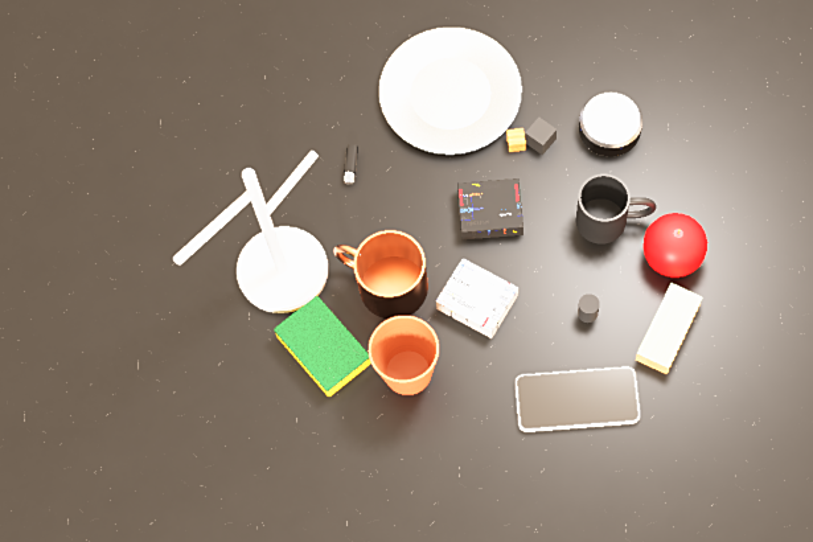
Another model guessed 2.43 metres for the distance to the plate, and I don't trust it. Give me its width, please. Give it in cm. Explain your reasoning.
Distance ≈ 215.6 cm
Opposite edges: (380, 90), (520, 90)
Span in the image = 520 - 380 = 140 px
Focal length ≈ 1570 px
Real span = distance · span in the image / focal length = 215.6 · 140 / 1570 = 19.2 cm
